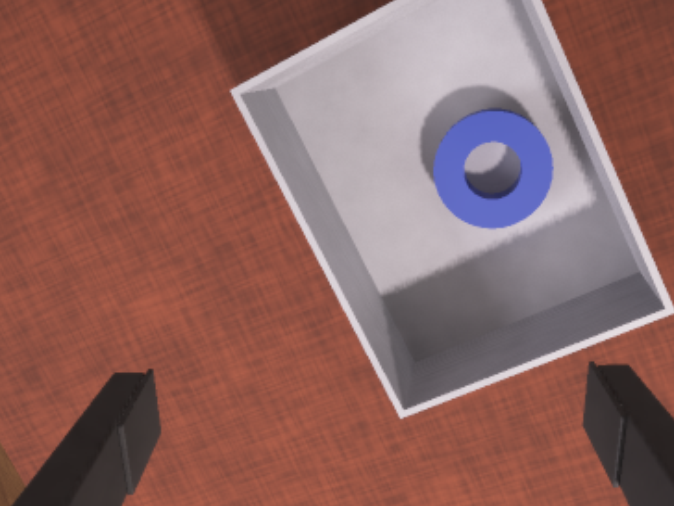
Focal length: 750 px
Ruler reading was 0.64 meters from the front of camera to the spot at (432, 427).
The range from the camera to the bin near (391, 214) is 0.595 meters.
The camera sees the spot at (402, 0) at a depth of 0.469 meters.
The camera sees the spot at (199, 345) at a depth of 0.663 meters.
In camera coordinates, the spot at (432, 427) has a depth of 0.64 meters.
